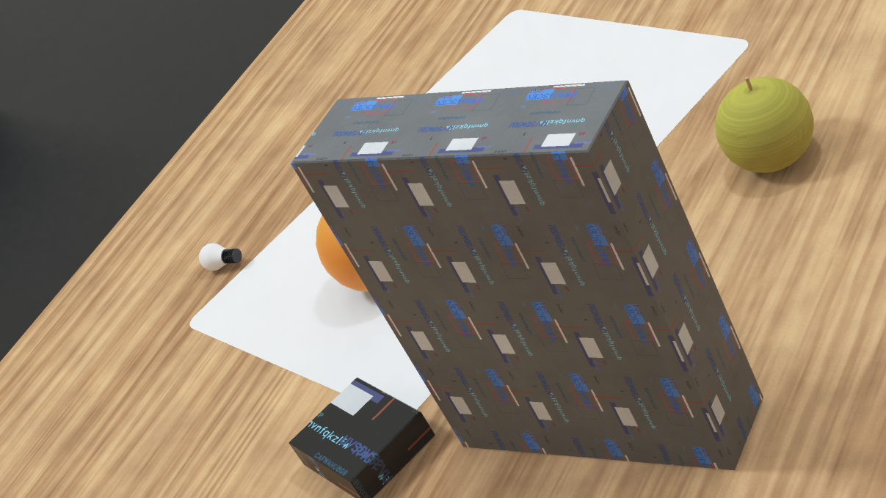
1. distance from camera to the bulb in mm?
1226 mm.
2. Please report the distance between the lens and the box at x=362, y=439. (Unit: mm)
977 mm.
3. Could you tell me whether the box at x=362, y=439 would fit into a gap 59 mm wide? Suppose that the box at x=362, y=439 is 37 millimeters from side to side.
Yep.
